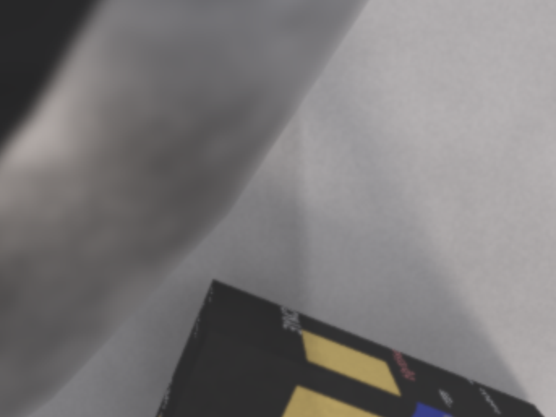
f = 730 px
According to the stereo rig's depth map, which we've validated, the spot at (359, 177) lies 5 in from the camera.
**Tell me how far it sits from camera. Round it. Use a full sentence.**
Seen from the camera, the spot at (359, 177) lies at a depth of 5 in.

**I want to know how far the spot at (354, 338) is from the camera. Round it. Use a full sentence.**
Along the camera's viewing axis, the spot at (354, 338) is 5 in out.

